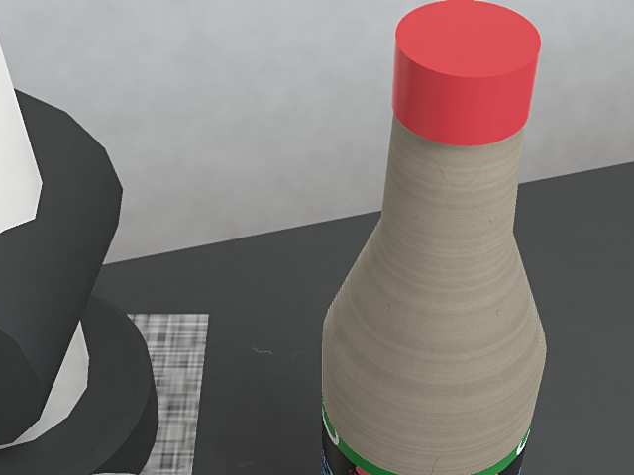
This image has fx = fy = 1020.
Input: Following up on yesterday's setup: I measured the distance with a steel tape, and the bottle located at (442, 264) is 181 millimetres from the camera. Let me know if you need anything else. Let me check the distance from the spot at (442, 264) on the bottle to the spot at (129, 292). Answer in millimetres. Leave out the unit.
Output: 211
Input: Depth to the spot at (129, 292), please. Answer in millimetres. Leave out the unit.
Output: 371
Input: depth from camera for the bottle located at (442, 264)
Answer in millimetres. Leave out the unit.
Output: 181
